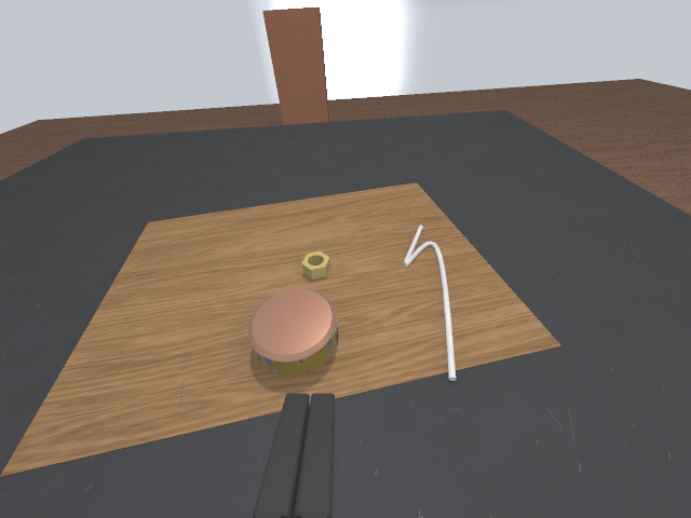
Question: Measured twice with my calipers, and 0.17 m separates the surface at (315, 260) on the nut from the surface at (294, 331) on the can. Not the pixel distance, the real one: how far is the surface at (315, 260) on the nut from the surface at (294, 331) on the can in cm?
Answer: 17 cm

